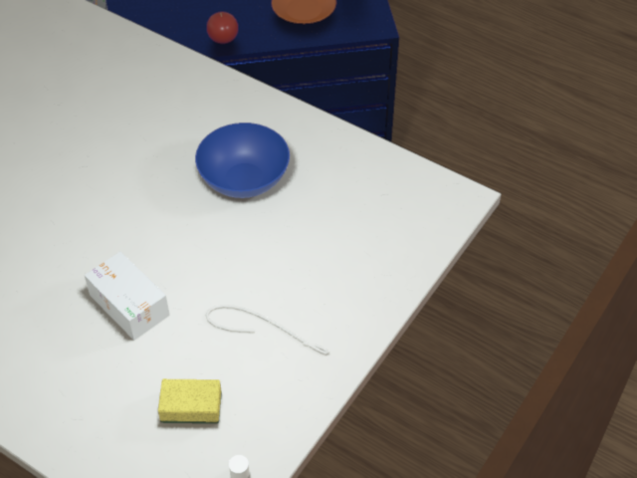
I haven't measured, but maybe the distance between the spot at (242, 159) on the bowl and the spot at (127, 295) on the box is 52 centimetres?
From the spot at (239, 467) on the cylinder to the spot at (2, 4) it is 124 centimetres.
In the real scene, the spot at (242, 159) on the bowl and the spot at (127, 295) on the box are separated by 39 centimetres, point to point.
